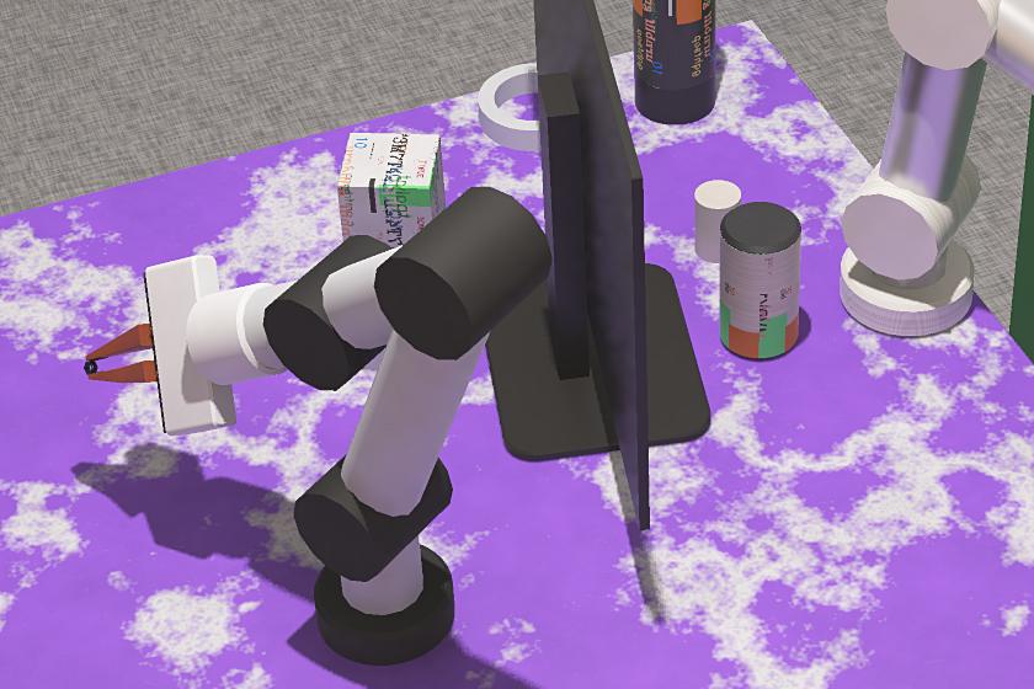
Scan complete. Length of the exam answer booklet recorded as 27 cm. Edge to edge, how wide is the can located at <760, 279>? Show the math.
Depth ≈ 216.7 cm
Opposite edges: (721, 280), (800, 281)
Size in the image = sqrt((800 - 721)^2 + (281 - 280)^2) = 79 px
Focal length ≈ 2650 px
Physical size = depth * size in the image / focal length = 216.7 * 79 / 2650 = 6.5 cm
